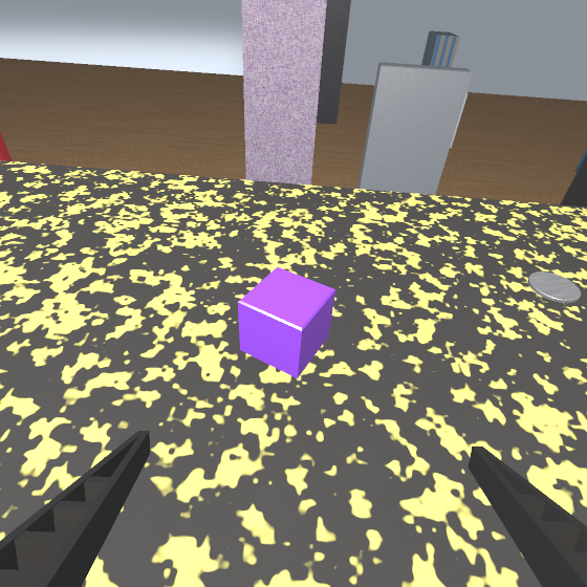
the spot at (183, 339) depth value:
16.1 centimeters.
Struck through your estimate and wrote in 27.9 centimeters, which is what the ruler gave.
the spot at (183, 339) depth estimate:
27.9 centimeters.
